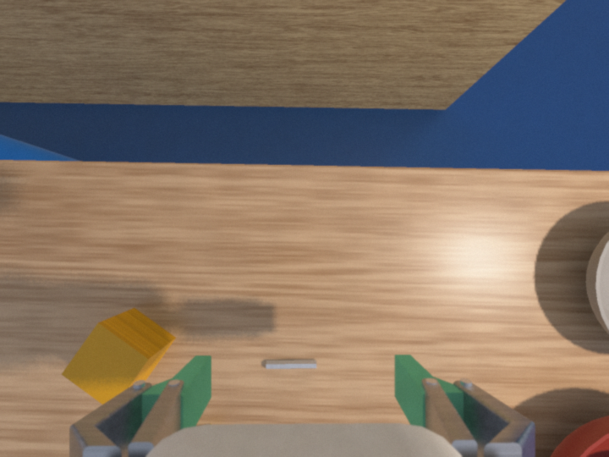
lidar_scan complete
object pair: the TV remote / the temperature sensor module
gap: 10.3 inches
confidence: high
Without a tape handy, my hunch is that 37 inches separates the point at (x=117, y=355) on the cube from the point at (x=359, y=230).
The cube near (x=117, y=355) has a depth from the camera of 8.9 inches.
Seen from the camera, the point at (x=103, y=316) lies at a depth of 10.8 inches.
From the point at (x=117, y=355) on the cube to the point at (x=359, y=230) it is 8.7 inches.
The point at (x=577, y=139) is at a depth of 35.1 inches.
